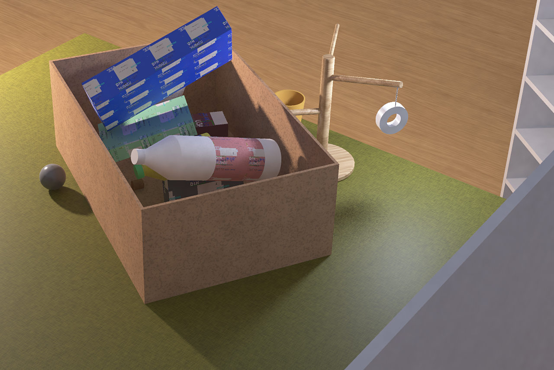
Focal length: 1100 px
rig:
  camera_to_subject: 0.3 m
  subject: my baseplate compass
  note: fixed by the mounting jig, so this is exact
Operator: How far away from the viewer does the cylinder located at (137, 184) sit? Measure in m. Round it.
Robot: 2.4 m.
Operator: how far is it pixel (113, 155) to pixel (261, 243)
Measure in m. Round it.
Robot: 0.4 m.
